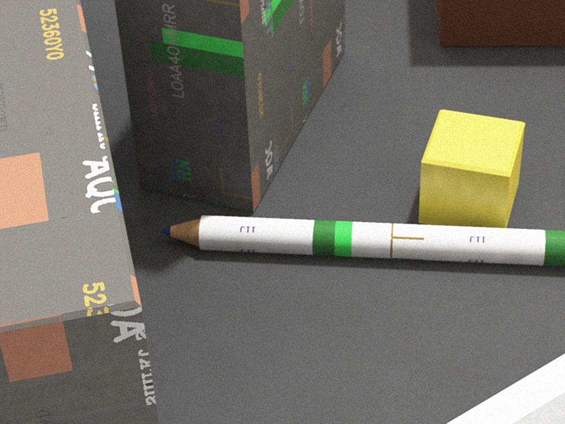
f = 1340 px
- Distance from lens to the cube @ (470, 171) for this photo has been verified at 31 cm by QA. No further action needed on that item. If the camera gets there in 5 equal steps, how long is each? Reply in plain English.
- That comes to 6.2 cm.
